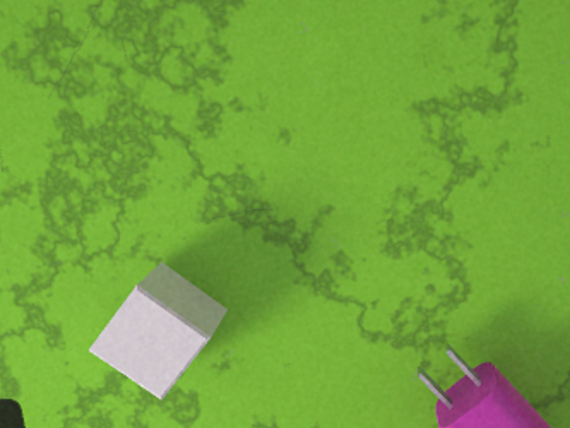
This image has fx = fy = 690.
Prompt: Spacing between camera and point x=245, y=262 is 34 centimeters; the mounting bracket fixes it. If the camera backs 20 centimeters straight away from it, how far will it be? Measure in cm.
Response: It works out to 54 centimeters.

